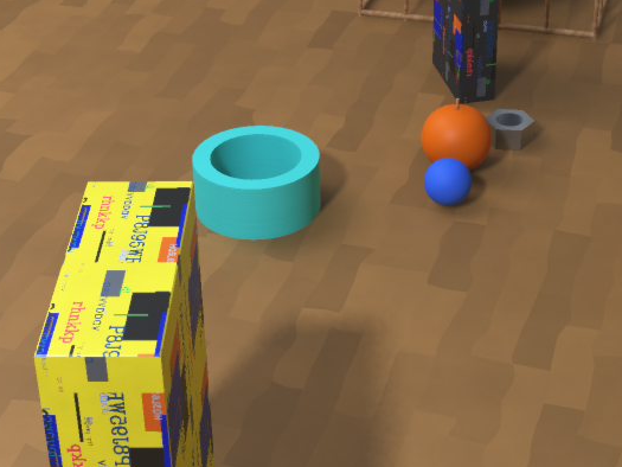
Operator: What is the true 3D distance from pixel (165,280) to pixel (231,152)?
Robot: 50 cm
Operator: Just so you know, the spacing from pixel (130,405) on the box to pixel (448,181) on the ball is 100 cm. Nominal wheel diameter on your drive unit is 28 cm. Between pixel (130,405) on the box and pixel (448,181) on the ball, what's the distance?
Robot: 100 cm
